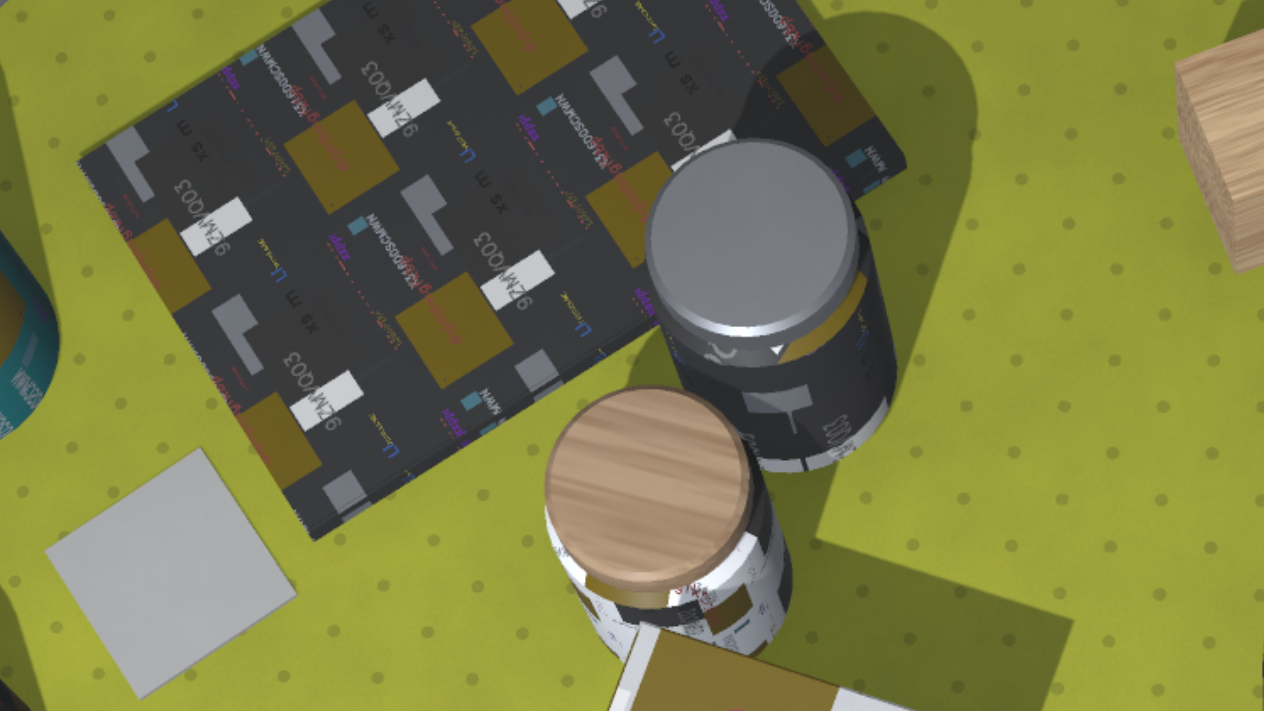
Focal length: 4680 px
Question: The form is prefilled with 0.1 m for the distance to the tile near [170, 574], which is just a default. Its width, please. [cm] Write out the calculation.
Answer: Depth ~ 139.0 cm
Opposite edges: (92, 625), (247, 522)
Size in pixels = sqrt((247 - 92)**2 + (625 - 522)**2) = 186 px
True size = depth * size in pixels / focal length = 139.0 * 186 / 4680 = 5.5 cm
